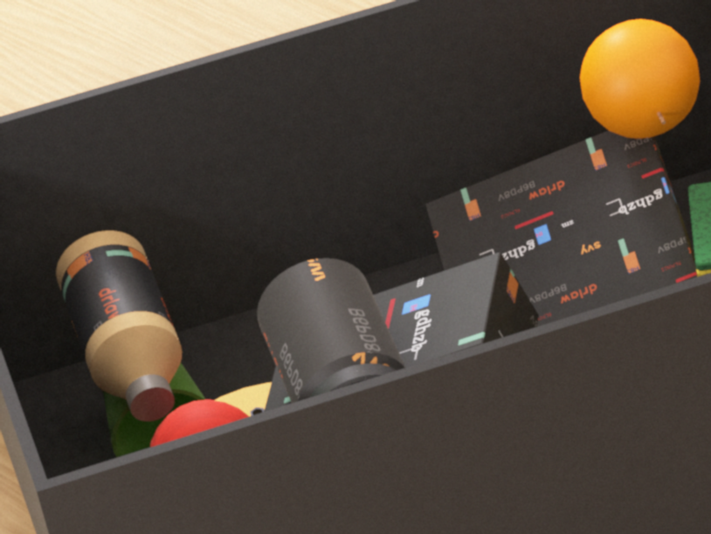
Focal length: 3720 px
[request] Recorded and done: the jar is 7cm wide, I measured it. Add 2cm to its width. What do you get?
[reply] 9cm
